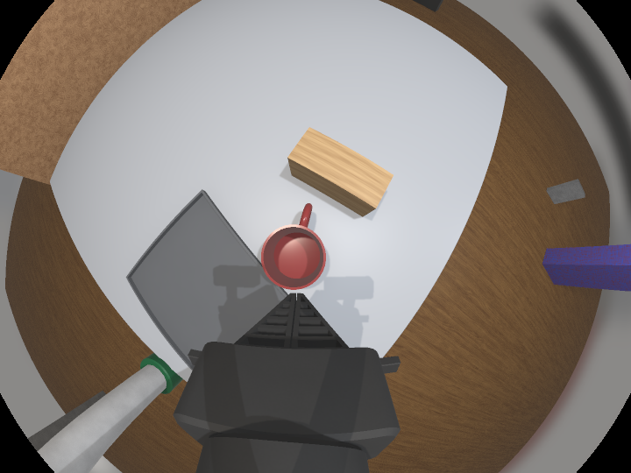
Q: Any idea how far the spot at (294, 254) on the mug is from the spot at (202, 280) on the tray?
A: 169 millimetres.
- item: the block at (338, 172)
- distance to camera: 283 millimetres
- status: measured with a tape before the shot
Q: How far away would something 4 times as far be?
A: 1132 millimetres.
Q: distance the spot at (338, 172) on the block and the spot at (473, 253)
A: 1332 millimetres.
